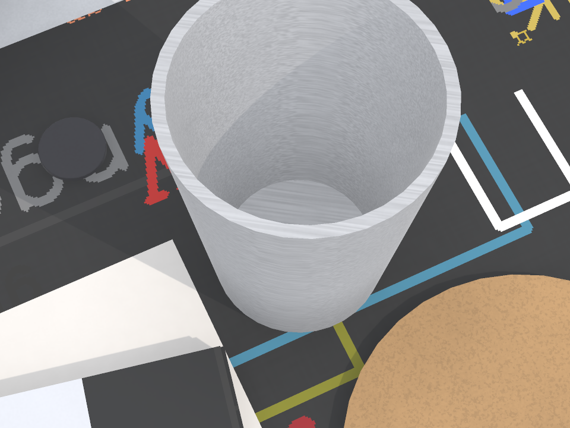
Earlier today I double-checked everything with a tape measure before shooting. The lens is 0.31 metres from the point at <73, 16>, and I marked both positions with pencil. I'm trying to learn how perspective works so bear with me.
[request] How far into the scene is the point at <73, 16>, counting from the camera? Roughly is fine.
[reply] 0.31 metres
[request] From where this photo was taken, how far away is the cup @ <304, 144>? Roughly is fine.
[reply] about 0.28 metres
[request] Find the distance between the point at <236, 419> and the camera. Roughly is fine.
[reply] about 0.26 metres
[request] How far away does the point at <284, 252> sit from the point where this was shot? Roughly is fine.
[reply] about 0.22 metres
